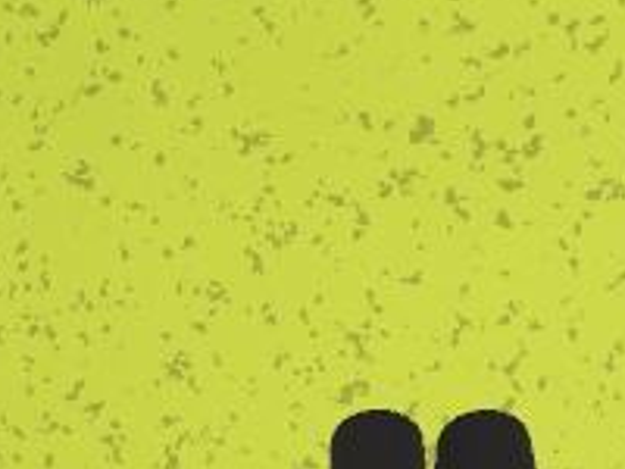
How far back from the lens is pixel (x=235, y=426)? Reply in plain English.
Along the camera's viewing axis, pixel (x=235, y=426) is 6 inches out.
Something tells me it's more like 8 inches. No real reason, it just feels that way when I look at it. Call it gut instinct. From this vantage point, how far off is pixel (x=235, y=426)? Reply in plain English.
The range from the camera to pixel (x=235, y=426) is 6 inches.
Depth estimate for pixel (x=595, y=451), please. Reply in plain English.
Pixel (x=595, y=451) sits 5.6 inches from the camera.
